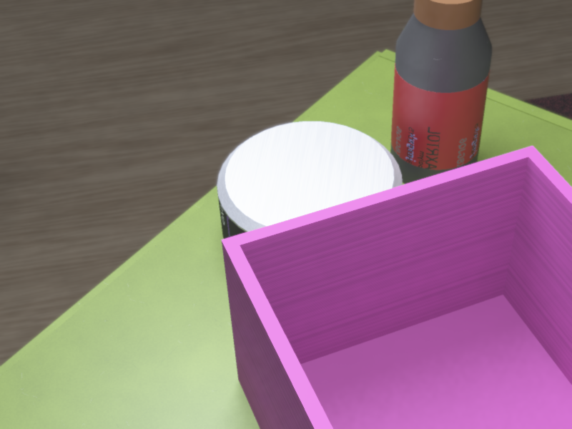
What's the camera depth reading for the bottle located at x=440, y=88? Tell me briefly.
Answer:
Roughly 42.5 centimeters from the viewpoint.
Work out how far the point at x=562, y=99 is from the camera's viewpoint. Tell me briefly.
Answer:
The depth is 194.6 centimeters.
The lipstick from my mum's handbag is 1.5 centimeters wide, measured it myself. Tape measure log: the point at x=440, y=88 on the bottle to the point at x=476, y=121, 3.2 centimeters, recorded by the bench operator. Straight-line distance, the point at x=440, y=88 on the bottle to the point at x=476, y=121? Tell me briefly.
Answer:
3.2 centimeters
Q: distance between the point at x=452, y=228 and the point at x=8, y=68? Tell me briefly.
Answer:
Straight line: 230.2 centimeters.
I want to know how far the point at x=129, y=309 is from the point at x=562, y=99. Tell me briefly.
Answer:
I get 166.4 centimeters.
